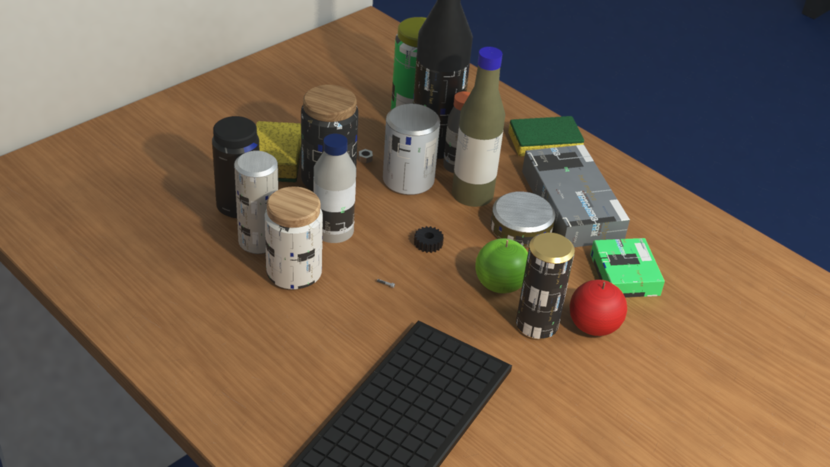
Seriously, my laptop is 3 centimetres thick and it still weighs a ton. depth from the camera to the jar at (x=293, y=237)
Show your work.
Actual size ≈ 6.8 cm
Edges: (265, 237), (322, 237)
Size in the image = 322 - 265 = 57 px
Focal length ≈ 1090 px
Distance from the camera = focal length * actual size / size in the image = 1090 * 6.8 / 57 = 130.0 cm
